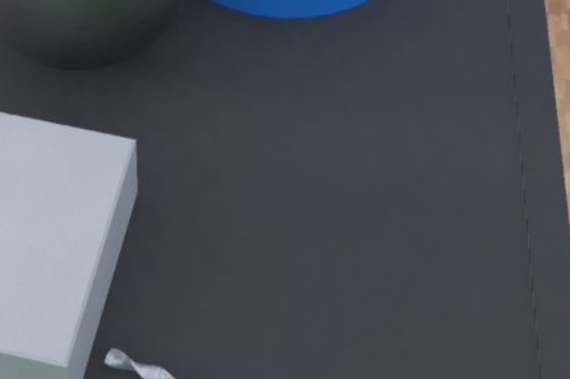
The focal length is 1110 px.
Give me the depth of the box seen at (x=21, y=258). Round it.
26 centimeters
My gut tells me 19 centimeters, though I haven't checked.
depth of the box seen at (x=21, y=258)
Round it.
26 centimeters
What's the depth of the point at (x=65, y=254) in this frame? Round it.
27 centimeters
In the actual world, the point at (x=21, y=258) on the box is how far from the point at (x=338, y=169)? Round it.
10 centimeters
